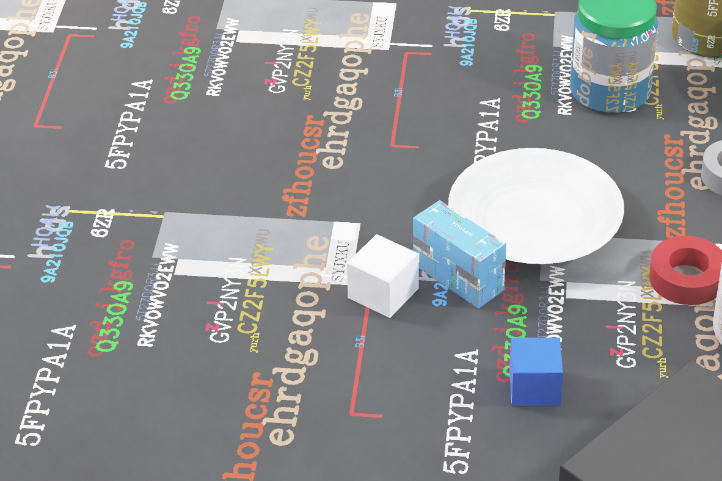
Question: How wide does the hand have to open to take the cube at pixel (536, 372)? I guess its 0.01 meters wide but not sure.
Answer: ~0.04 meters

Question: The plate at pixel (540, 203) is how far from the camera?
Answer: ~1.56 meters

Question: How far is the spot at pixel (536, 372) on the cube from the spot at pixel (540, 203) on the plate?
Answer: ~0.23 meters

